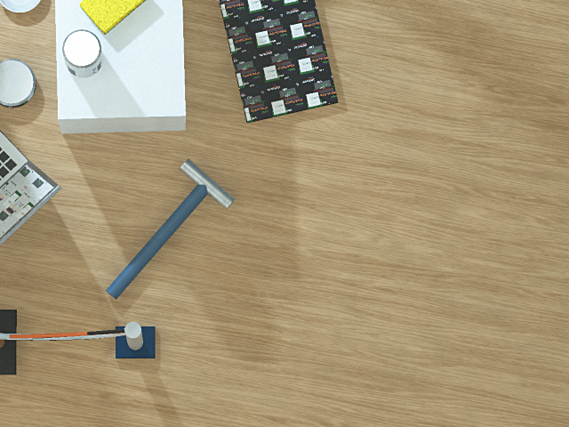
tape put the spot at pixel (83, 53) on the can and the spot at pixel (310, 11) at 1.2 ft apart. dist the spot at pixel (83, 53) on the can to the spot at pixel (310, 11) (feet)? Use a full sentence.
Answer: Taking depth into account, the spot at pixel (83, 53) on the can and the spot at pixel (310, 11) are 1.2 ft apart.
